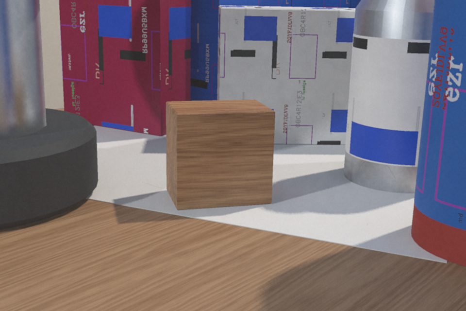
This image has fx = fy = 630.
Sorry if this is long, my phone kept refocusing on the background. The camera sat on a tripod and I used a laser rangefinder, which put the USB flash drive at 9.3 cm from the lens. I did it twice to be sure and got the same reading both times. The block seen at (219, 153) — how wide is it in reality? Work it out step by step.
Depth ≈ 31.7 cm
Edge pixels: (166, 155), (273, 154)
Span in the image = sqrt((273 - 166)^2 + (155 - 154)^2) = 107 px
Actual span = depth * span in the image / focal length = 31.7 * 107 / 630 = 5.4 cm
